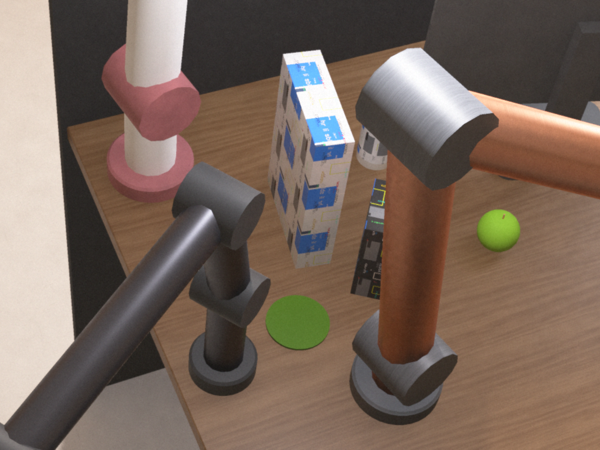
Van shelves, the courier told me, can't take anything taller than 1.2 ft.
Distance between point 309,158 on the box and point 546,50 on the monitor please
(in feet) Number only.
1.5

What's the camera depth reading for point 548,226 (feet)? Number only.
6.6

